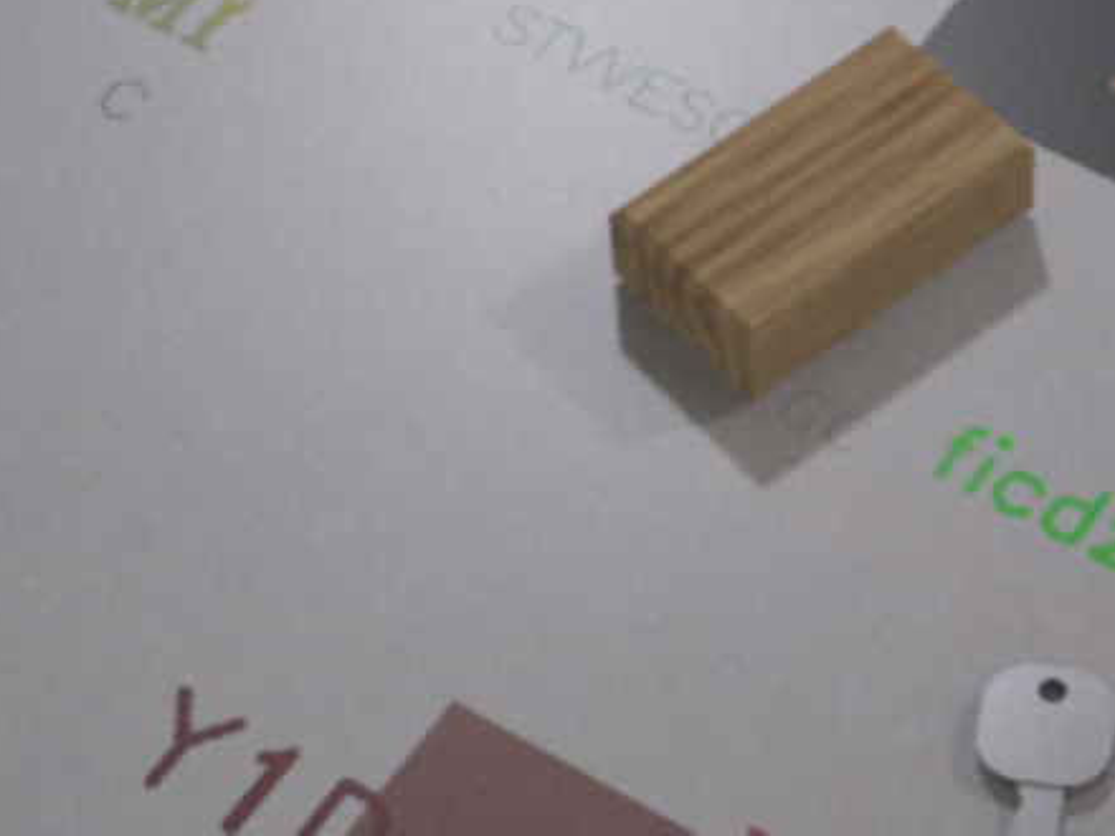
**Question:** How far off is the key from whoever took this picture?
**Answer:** 0.615 meters

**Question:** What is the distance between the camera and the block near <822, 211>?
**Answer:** 0.655 meters

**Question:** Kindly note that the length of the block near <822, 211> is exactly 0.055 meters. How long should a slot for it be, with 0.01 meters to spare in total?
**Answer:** 0.065 meters

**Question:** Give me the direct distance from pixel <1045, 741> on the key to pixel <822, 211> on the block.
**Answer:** 0.086 meters

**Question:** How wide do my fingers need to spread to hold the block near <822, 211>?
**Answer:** 0.033 meters

